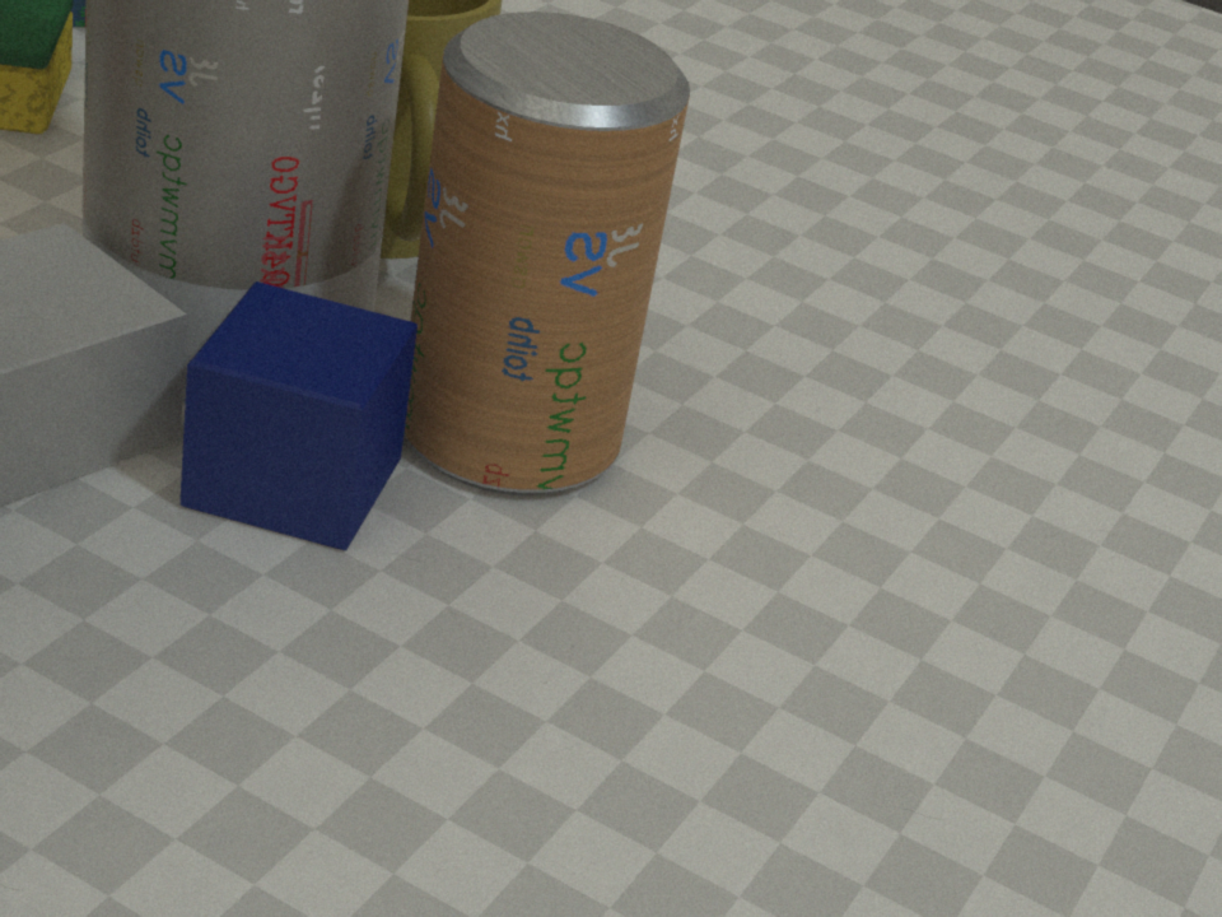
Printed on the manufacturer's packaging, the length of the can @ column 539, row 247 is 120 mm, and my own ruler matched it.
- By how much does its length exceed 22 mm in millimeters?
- 98 mm
